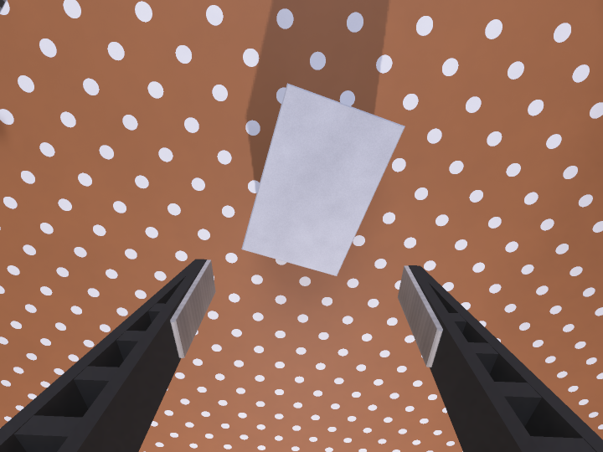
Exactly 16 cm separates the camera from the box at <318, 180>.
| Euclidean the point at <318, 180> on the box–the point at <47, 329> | 34 cm |
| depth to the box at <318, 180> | 16 cm |
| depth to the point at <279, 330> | 30 cm |
